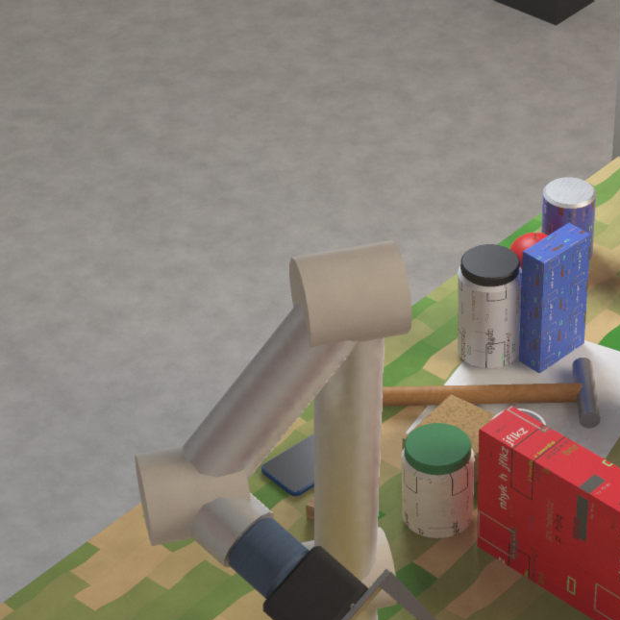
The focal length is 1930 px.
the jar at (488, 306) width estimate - 0.08 m
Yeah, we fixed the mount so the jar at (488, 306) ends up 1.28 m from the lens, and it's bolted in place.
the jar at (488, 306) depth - 1.28 m
